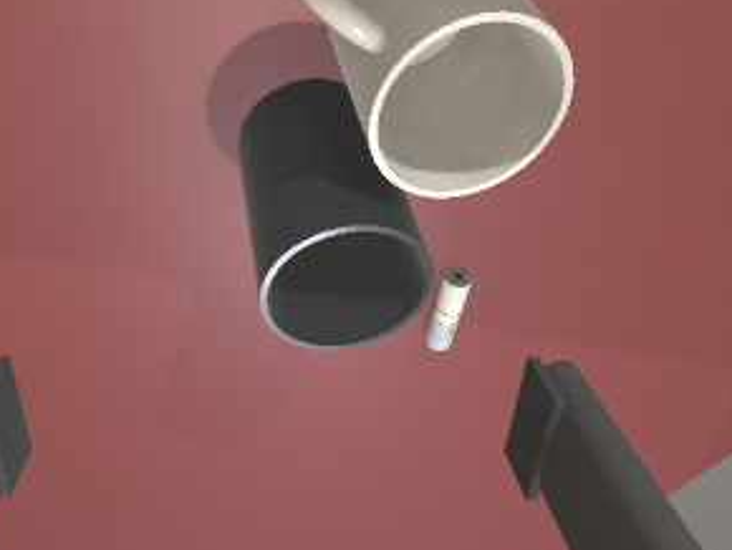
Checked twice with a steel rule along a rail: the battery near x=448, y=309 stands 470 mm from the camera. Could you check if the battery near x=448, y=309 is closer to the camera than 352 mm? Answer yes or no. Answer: no
